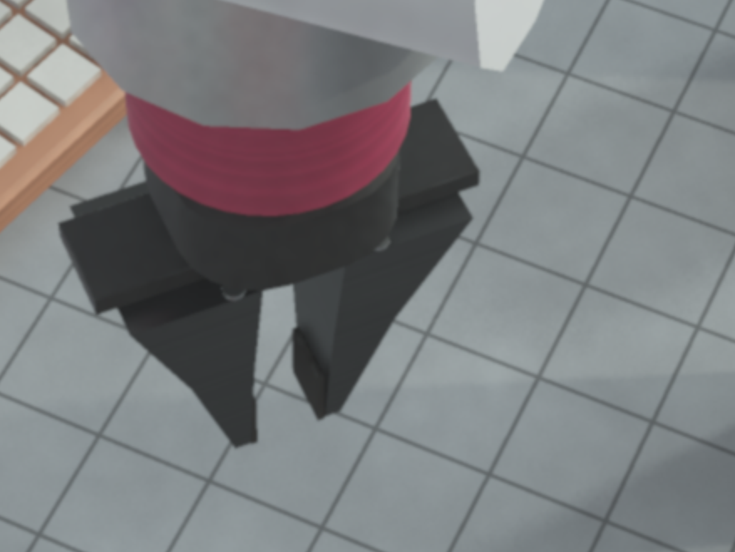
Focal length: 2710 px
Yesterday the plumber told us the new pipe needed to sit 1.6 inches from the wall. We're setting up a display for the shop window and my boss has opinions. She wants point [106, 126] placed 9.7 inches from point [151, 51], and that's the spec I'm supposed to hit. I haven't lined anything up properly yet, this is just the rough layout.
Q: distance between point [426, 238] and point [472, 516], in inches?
Estimated: 7 inches.
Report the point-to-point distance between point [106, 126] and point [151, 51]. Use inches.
Somewhere around 12.9 inches.
